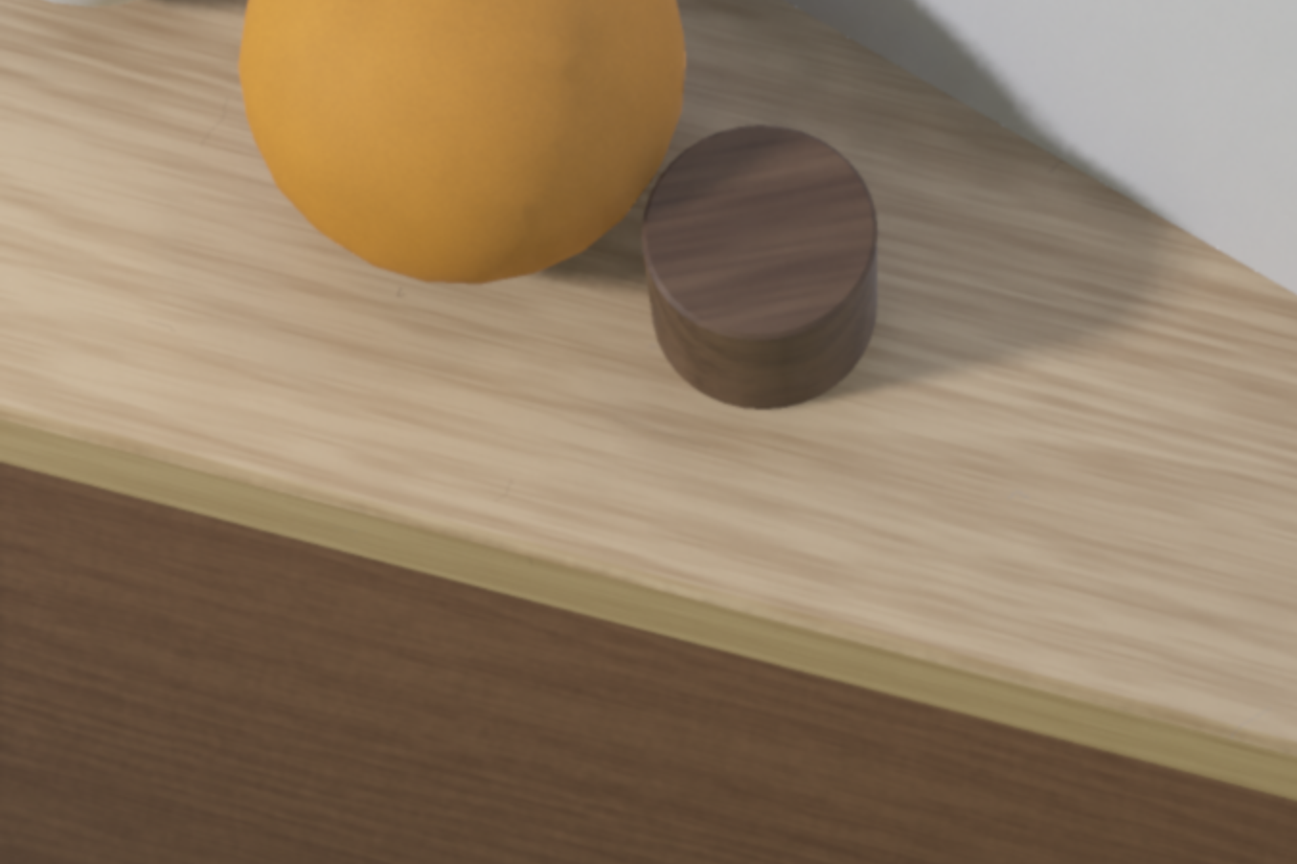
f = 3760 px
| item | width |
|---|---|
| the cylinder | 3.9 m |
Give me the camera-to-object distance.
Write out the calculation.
3.9 m can't be right, so I'll go by the picture.
Real size ~ 3.9 cm
Opposite edges: (646, 267), (876, 267)
Size in the image = 876 - 646 = 230 px
Distance = focal length * real size / size in the image = 3760 * 3.9 / 230 = 63.8 cm
